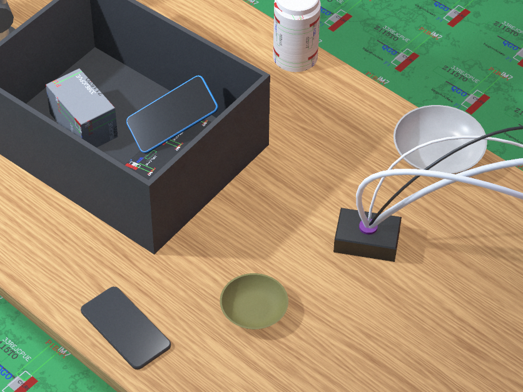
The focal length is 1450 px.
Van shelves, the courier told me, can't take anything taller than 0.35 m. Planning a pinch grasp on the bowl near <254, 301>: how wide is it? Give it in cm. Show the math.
Distance ≈ 222.6 cm
Edge pixels: (219, 301), (288, 301)
Apparent span = 288 - 219 = 69 px
Actual span = distance · apparent span / focal length = 222.6 · 69 / 1450 = 10.6 cm
